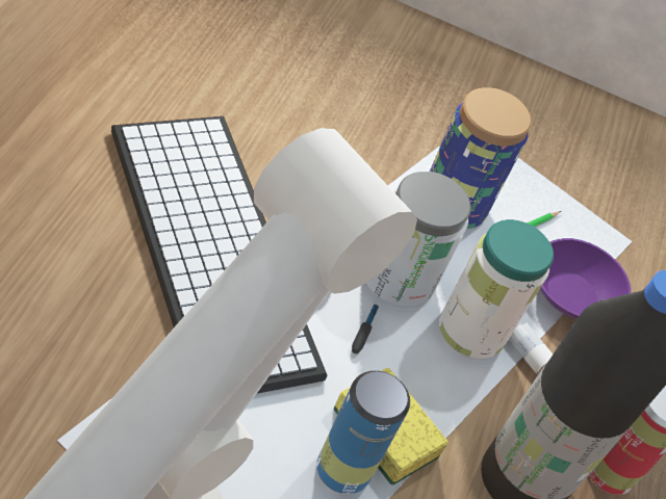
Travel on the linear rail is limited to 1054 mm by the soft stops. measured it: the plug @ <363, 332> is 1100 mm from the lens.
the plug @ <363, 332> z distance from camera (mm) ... 1100
